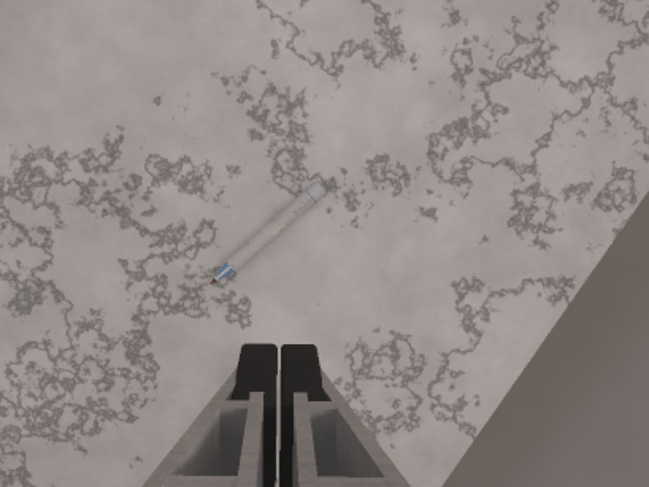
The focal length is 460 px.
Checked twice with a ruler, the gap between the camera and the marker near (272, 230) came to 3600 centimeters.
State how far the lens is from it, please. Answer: About 36.1 centimeters, going by the photo. Is 3600 centimeters a typo?
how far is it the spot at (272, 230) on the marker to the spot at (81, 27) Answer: 21.6 centimeters
